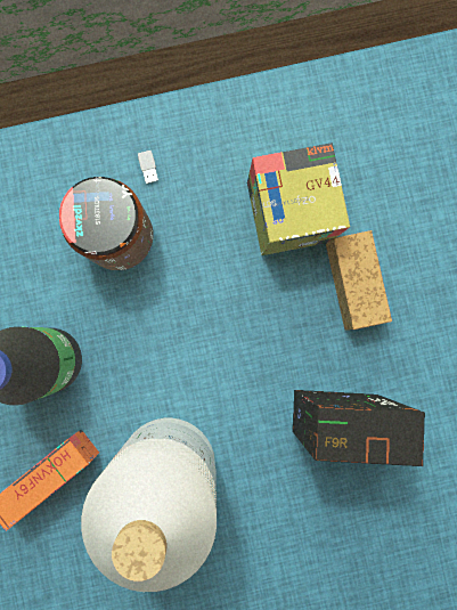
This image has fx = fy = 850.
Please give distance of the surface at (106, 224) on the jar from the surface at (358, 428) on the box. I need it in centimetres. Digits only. 24.5
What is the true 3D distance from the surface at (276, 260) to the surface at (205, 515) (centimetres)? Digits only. 31.3
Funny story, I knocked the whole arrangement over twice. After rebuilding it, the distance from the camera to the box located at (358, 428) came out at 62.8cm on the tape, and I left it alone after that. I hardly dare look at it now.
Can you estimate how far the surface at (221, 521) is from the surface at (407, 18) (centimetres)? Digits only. 107.9
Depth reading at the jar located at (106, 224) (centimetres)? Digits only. 66.8
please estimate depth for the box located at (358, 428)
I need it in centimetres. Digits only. 62.8
